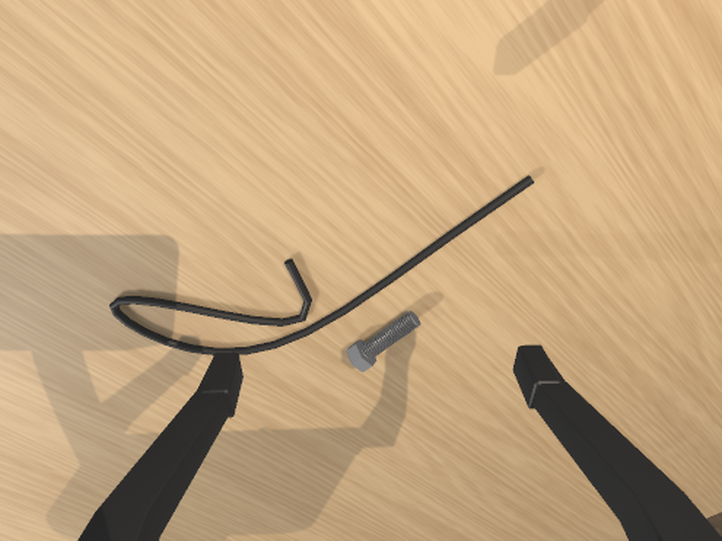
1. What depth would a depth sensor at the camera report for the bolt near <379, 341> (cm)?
26.1
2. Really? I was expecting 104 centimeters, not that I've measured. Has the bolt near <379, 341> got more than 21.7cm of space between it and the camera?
Yes
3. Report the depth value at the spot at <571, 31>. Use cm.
19
